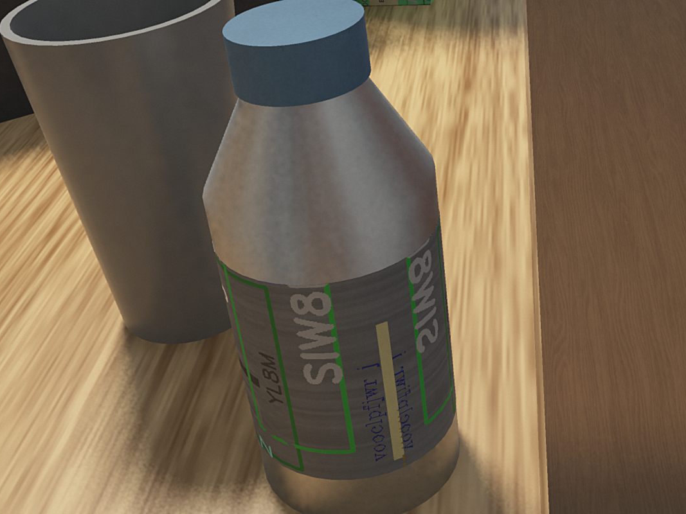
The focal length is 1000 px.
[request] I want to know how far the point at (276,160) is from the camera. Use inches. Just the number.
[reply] 8.1
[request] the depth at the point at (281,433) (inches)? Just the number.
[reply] 9.5
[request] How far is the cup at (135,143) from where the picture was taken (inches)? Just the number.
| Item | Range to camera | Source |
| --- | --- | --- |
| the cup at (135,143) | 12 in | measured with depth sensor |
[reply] 12
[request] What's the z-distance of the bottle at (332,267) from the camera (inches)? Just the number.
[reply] 9
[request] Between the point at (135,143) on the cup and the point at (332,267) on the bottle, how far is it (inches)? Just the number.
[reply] 4.1
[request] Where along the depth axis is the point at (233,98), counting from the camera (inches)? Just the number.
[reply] 12.7
